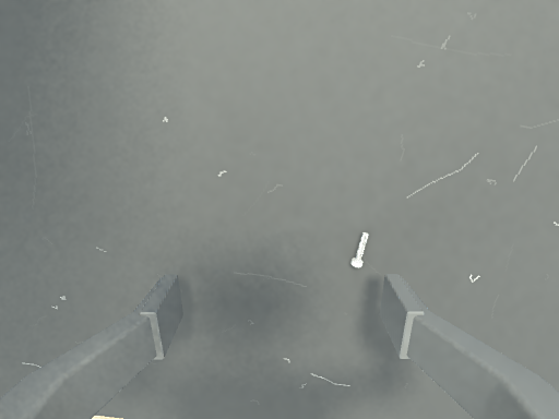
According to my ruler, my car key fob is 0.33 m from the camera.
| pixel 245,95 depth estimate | 0.129 m |
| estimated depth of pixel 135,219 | 0.151 m |
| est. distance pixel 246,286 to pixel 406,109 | 0.118 m |
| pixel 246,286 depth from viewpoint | 0.165 m |
